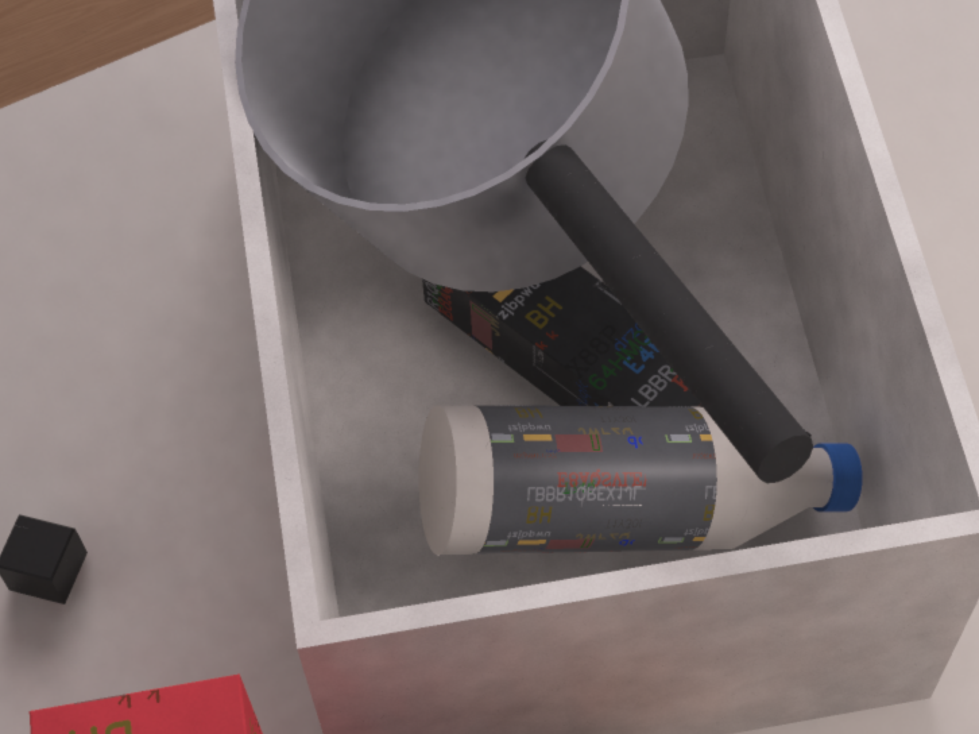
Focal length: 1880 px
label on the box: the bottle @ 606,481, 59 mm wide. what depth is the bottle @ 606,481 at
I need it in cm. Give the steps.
True size = 5.9 cm (your figure)
Edges: (641, 406), (641, 549)
Apparent size = 549 - 406 = 143 px
Distance = focal length * true size / apparent size = 1880 * 5.9 / 143 = 77.6 cm
